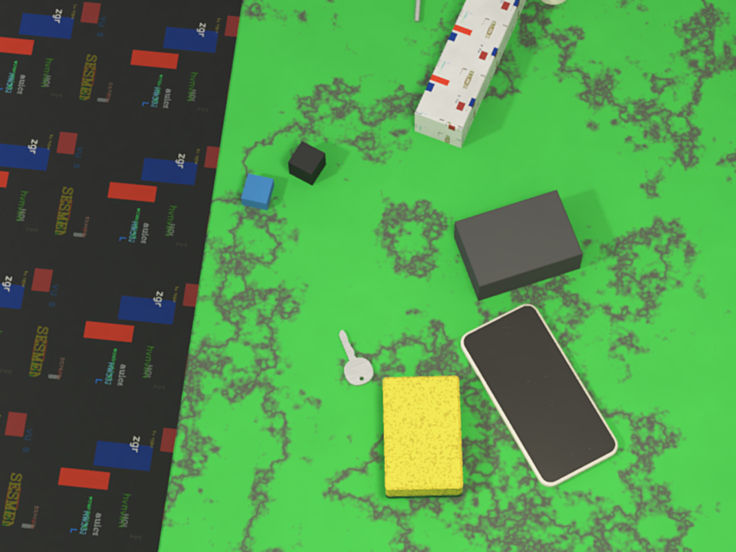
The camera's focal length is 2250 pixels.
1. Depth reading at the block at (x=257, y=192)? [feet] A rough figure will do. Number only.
6
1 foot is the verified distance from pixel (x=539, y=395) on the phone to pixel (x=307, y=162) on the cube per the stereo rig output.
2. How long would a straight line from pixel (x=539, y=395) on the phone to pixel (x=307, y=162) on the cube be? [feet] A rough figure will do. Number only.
1
